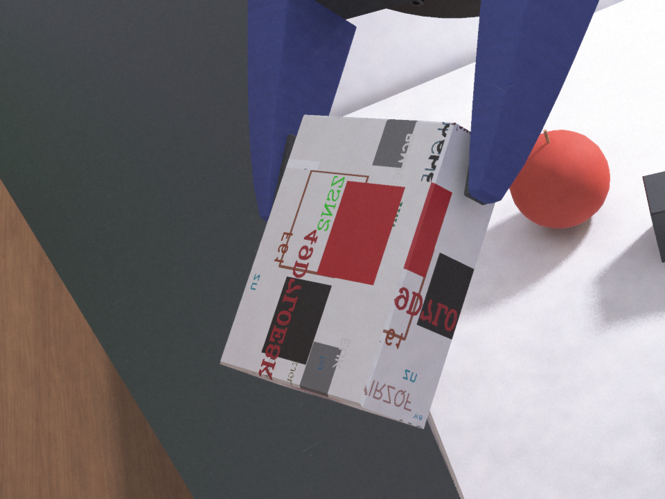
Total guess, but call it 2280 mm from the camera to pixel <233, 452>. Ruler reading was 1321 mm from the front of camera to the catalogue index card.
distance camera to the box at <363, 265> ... 364 mm
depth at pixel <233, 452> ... 2268 mm
